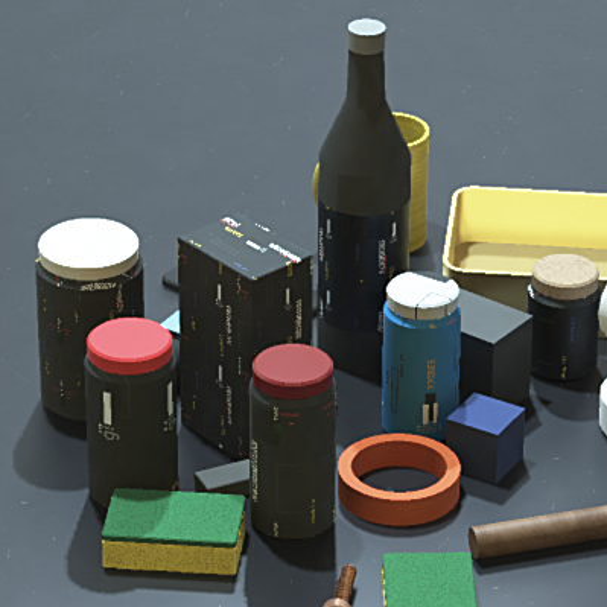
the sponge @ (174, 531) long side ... 11 cm
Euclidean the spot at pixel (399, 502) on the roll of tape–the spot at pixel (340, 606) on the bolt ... 15 cm
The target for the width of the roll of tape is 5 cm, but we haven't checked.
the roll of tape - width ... 9 cm
